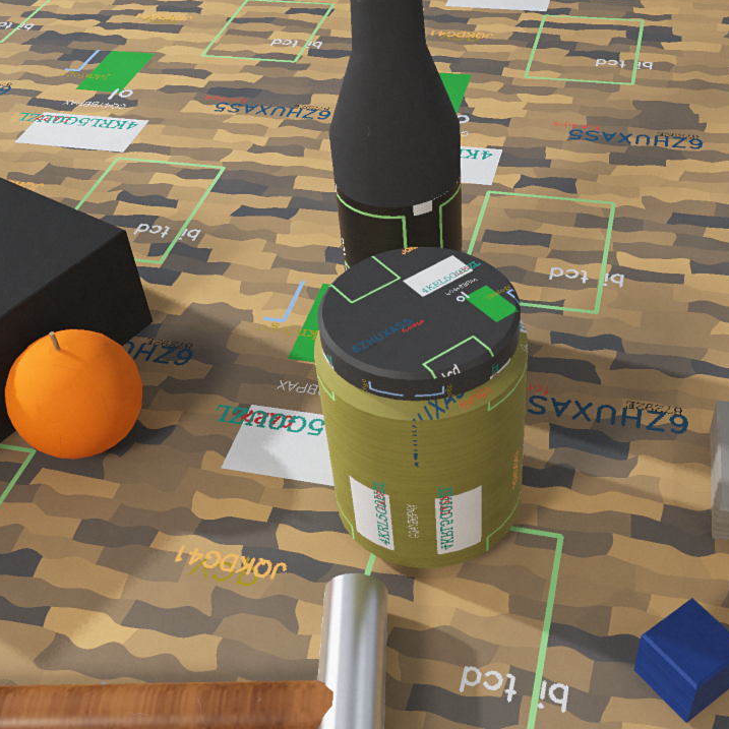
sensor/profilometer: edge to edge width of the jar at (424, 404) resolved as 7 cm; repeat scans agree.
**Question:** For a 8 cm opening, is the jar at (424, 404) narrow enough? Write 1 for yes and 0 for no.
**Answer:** 1

